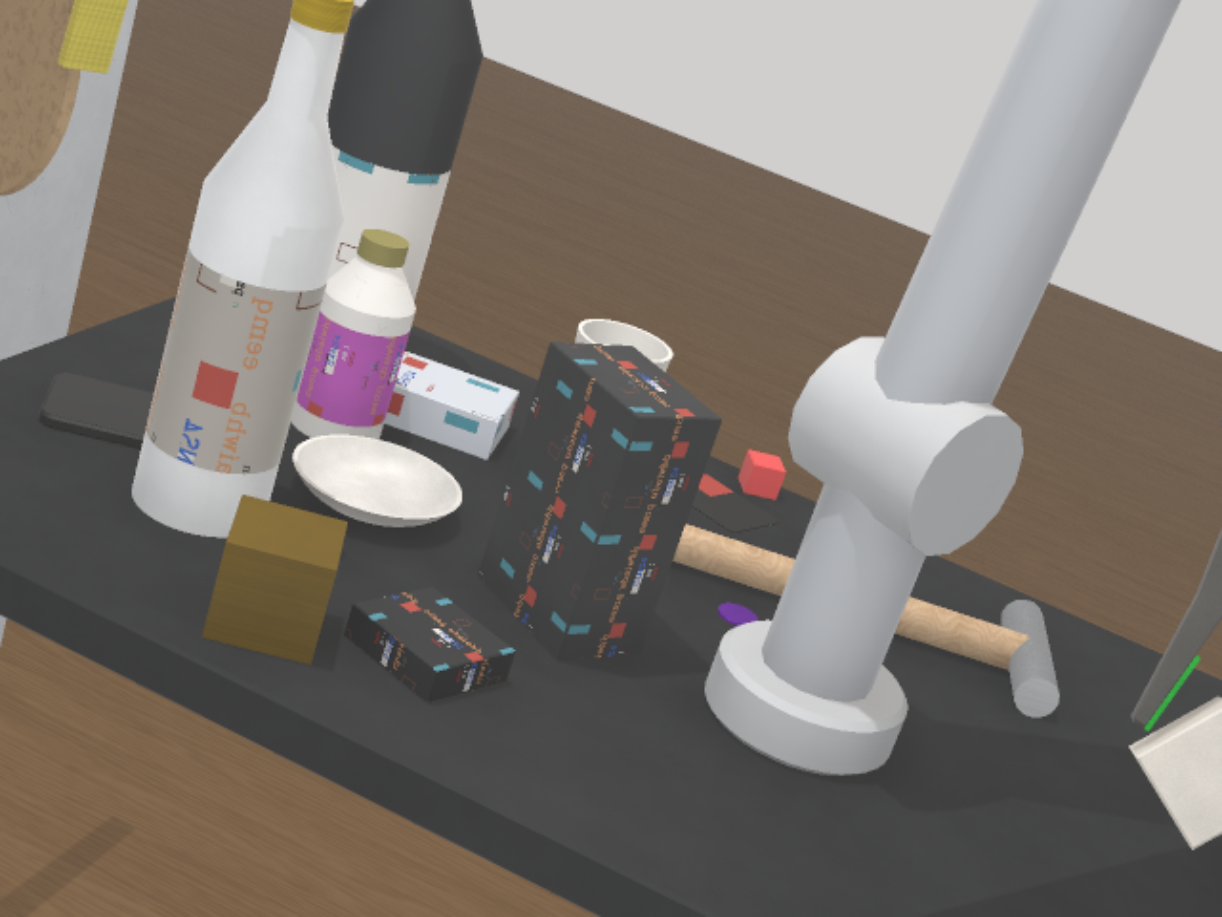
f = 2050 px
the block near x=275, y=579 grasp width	2.2 in
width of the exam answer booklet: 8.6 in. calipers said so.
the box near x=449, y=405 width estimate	3.1 in
